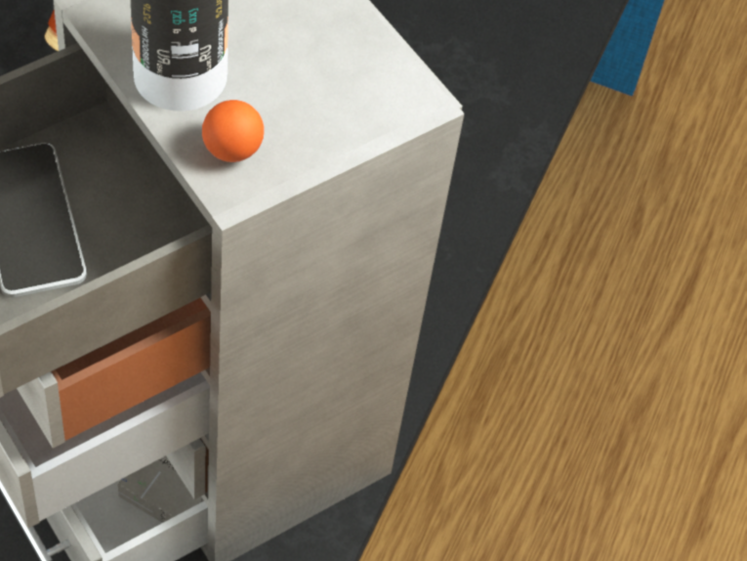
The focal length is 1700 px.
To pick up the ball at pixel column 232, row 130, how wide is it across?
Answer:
0.05m
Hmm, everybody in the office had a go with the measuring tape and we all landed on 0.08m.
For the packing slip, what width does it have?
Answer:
0.08m
